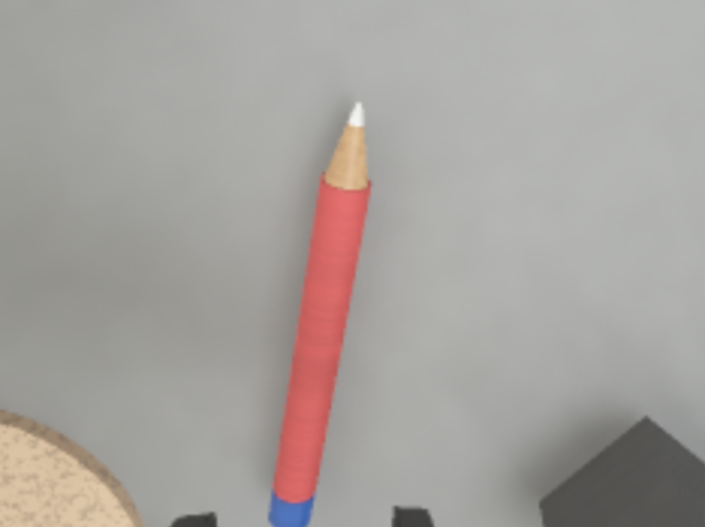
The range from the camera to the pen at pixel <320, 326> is 15.8 centimeters.
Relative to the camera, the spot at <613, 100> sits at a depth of 13.7 centimeters.
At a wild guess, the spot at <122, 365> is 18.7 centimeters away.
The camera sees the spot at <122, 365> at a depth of 18.2 centimeters.
